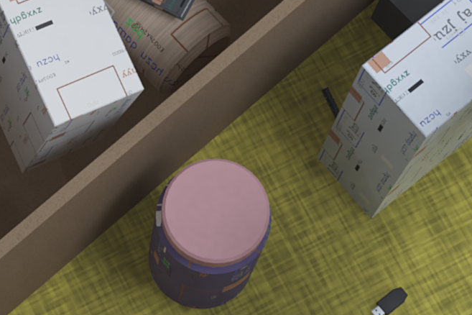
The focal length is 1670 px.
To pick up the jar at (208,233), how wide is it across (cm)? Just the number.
7.4

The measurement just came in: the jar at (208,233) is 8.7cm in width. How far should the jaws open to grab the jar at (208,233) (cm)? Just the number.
8.7

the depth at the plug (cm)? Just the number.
143.2

